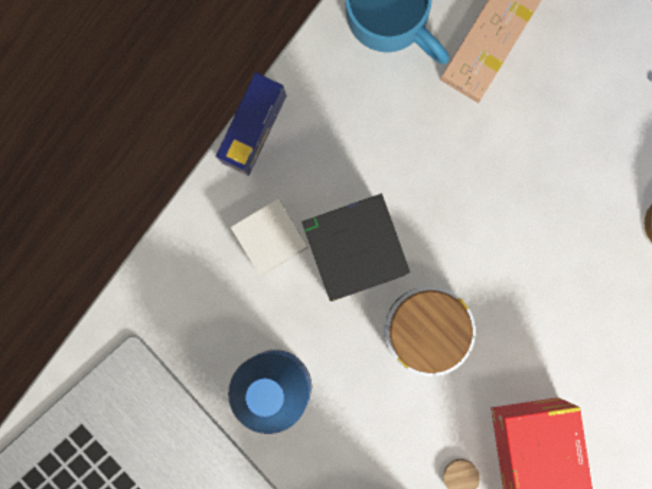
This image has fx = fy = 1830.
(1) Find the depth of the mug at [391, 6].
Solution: 1.66 meters
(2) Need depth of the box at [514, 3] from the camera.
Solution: 1.63 meters
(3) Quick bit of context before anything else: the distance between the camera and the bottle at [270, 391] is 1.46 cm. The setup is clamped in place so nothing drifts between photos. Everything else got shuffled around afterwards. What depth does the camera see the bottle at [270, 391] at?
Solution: 1.46 cm can't be right. It looks like about 1.46 meters.
